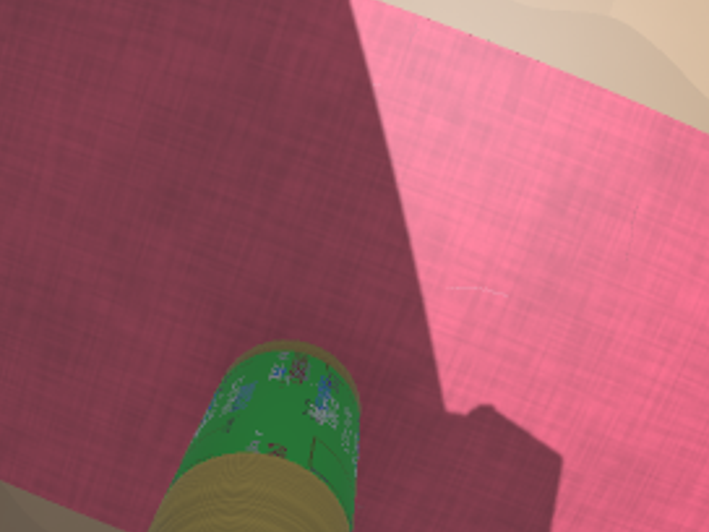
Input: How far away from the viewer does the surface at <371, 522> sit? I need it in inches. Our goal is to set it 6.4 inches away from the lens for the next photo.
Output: 16
